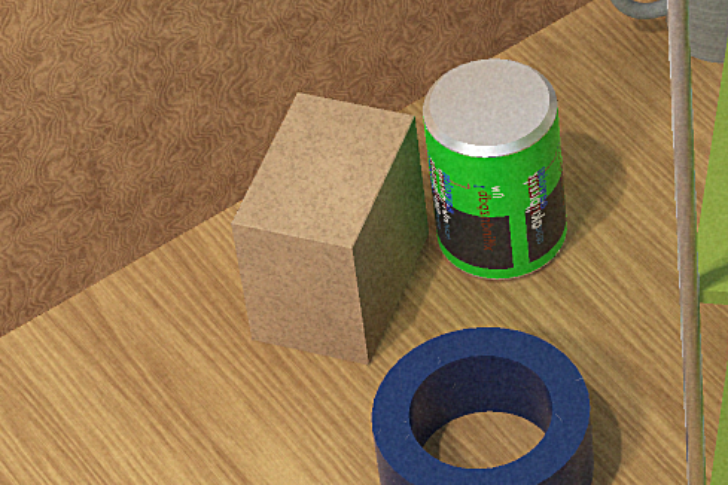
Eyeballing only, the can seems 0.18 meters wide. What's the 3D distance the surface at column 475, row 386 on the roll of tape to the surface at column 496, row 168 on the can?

around 0.12 meters

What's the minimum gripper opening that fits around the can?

around 0.07 meters

